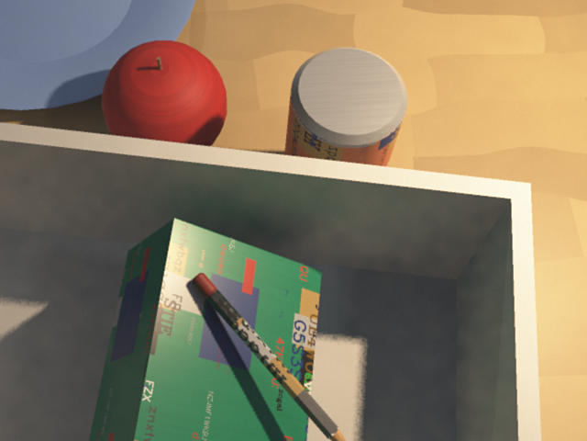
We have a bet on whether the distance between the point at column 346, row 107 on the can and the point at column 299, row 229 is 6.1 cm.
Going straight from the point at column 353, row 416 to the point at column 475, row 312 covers 9.7 cm.
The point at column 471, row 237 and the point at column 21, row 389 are 28.4 cm apart.
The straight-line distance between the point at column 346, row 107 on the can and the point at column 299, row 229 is 8.4 cm.
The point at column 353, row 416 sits 47.5 cm from the camera.
